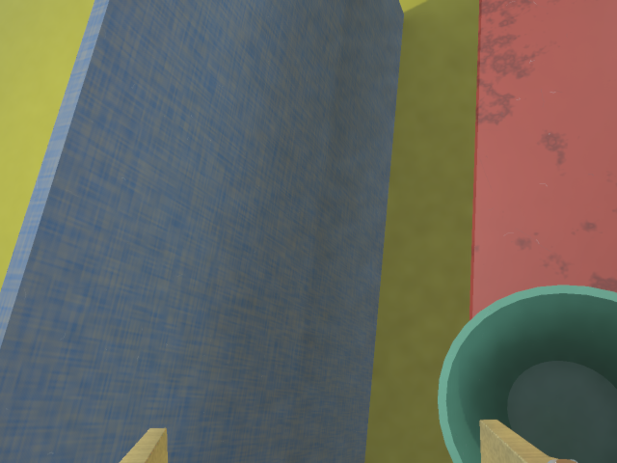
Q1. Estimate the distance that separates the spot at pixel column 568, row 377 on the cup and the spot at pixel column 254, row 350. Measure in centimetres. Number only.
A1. 37

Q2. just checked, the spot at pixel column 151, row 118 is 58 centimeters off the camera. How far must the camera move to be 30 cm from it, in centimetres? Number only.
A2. 28

